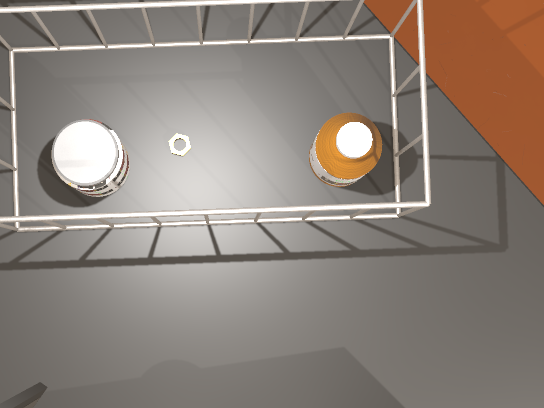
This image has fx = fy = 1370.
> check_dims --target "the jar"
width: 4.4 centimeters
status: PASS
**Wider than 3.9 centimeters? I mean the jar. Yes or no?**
Yes.

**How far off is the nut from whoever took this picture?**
Approximately 95.9 centimeters.

